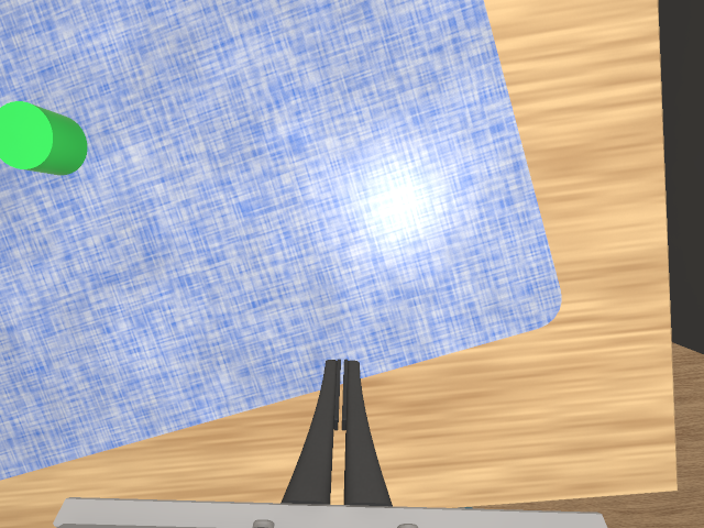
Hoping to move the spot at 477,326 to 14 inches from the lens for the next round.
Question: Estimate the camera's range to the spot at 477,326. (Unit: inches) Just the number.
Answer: 8

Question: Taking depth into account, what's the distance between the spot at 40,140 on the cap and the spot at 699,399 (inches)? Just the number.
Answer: 63

